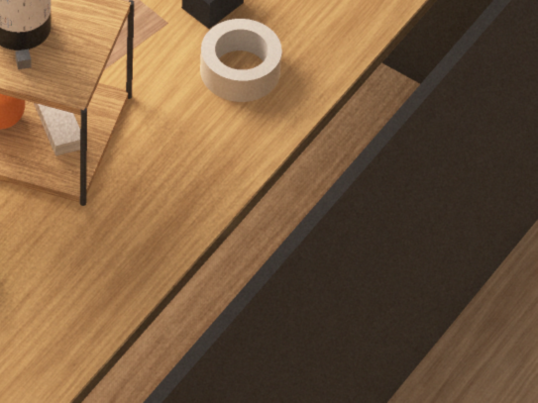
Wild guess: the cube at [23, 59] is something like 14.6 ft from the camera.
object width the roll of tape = 0.4 ft
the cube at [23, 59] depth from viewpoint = 17.1 ft
